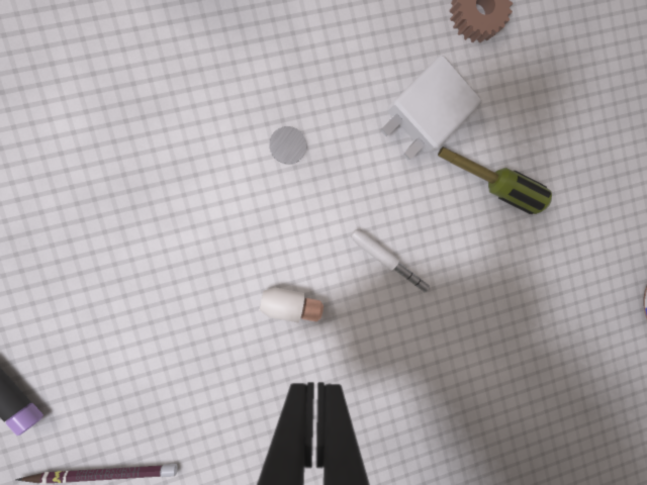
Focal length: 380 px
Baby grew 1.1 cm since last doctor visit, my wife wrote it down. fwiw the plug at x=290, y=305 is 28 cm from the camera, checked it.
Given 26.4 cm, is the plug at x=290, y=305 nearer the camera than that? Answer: No
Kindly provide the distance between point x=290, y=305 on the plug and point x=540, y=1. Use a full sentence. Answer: In the real scene, point x=290, y=305 on the plug and point x=540, y=1 are separated by 32.8 cm, point to point.
